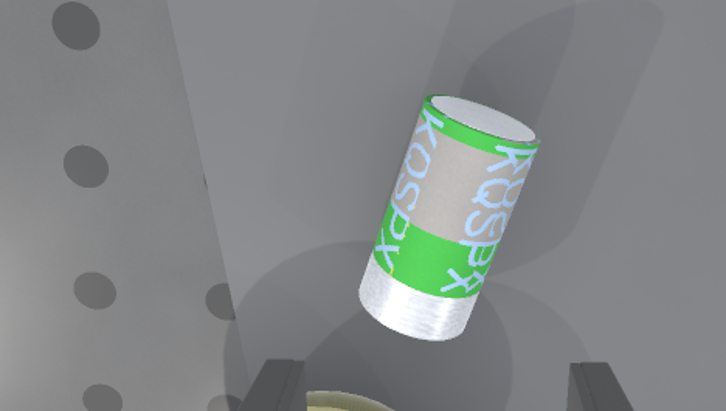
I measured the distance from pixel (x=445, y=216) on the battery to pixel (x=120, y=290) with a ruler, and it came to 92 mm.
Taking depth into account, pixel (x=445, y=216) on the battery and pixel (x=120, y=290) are 92 mm apart.
